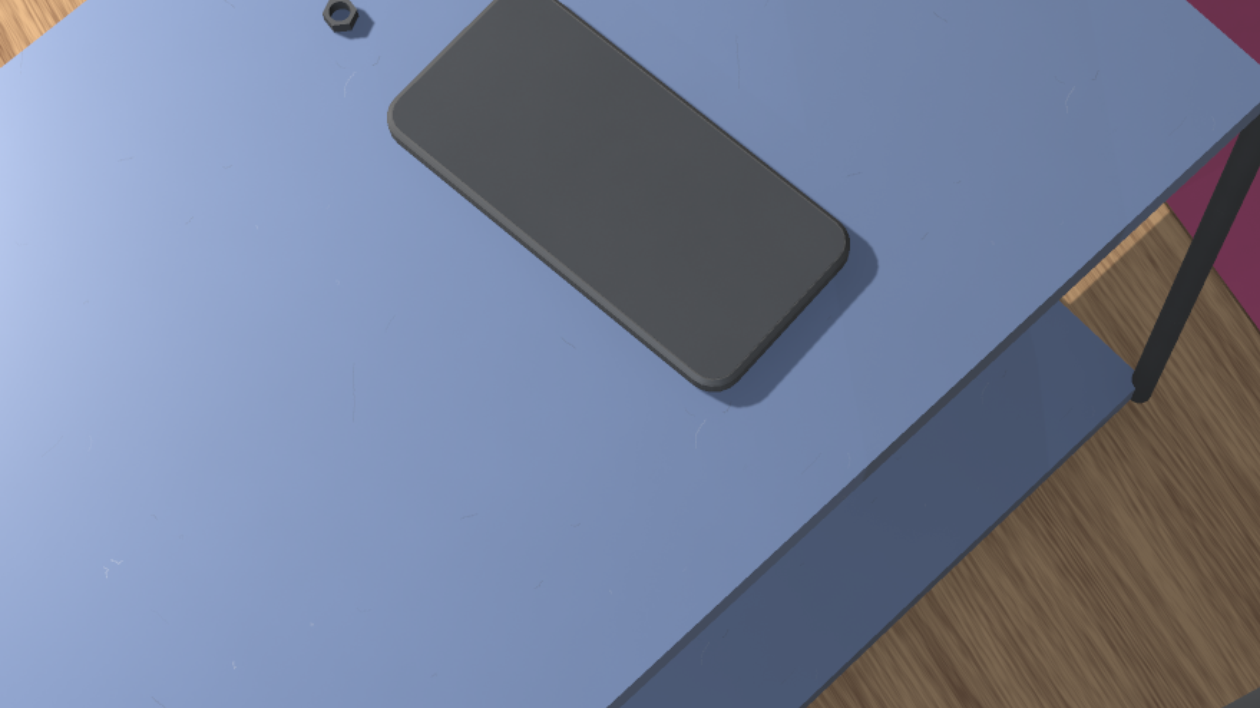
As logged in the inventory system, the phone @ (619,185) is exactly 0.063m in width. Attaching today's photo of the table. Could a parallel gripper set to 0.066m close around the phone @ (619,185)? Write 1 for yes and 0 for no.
1

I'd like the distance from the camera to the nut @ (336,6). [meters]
0.749

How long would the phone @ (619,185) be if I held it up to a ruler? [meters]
0.13

